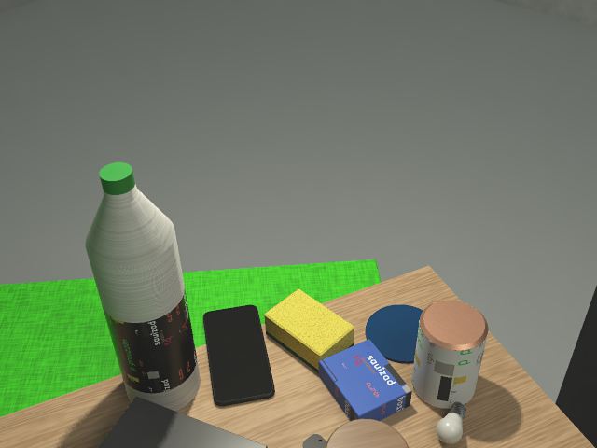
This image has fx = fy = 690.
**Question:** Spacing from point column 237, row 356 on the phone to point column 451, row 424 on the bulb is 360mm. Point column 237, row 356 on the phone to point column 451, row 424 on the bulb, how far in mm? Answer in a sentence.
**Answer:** I get 360mm.

